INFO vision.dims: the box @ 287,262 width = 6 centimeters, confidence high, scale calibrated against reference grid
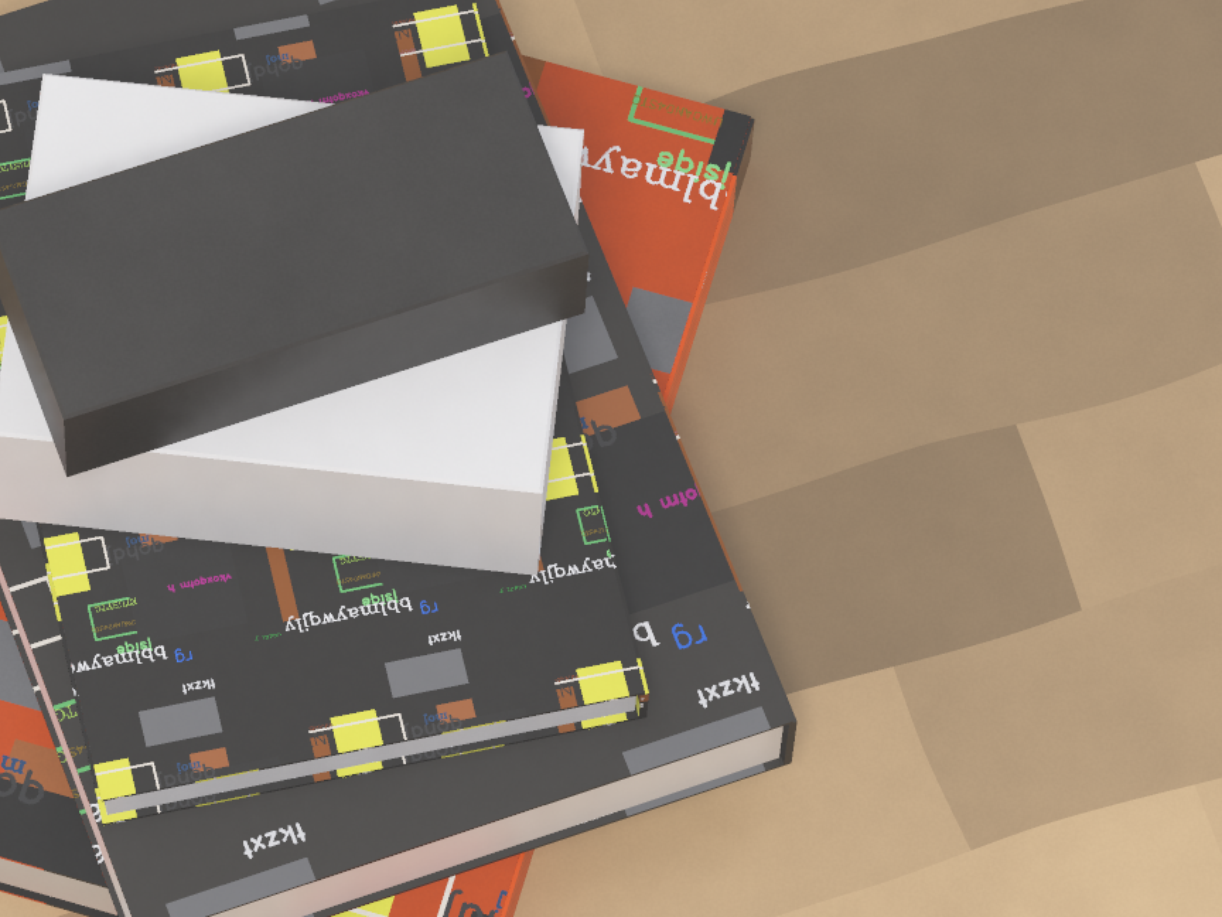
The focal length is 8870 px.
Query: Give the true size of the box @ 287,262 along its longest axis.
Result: ~12 centimeters.
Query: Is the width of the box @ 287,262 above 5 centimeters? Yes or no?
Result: Yes.
